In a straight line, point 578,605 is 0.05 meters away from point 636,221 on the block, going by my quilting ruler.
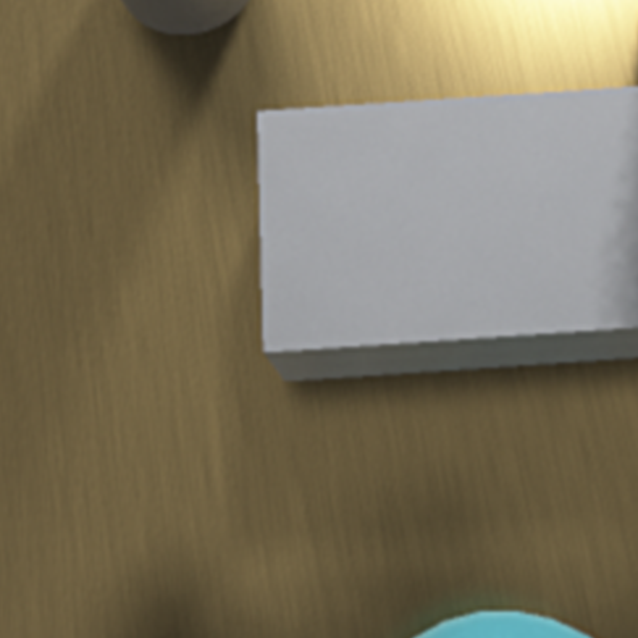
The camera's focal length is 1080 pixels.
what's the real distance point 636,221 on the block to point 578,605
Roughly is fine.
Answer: 0.05 meters
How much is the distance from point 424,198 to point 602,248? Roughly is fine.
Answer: 0.02 meters
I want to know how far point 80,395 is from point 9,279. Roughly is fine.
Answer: 0.02 meters
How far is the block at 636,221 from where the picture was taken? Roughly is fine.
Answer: 0.13 meters
